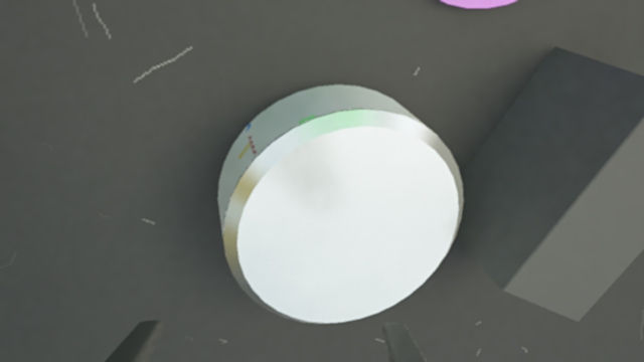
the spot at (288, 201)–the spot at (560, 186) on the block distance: 3.6 in
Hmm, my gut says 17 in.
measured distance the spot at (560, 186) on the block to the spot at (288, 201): 3.6 in
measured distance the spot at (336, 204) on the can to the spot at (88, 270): 4 in
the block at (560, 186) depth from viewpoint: 6.5 in
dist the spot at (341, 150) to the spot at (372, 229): 1.3 in
